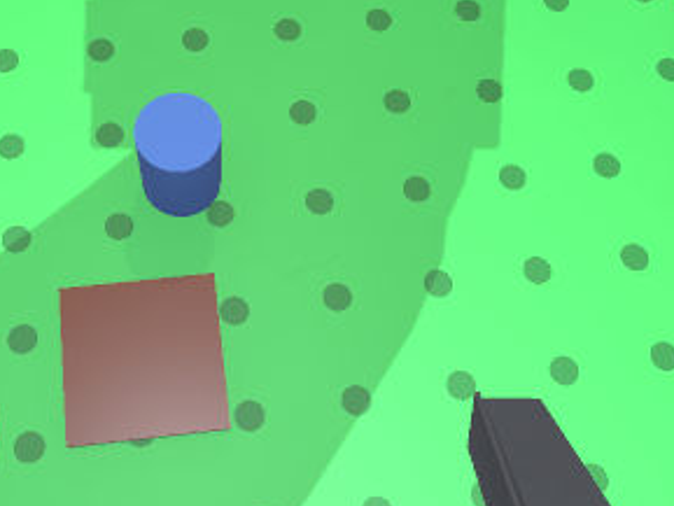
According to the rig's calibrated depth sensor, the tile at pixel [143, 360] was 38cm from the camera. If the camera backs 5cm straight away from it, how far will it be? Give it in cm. Going by the figure you gave, it's 43cm.
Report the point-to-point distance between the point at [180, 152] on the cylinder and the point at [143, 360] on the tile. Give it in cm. I get 8.3cm.
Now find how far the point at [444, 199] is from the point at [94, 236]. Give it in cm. 14.8cm
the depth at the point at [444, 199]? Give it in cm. 42cm from the camera.
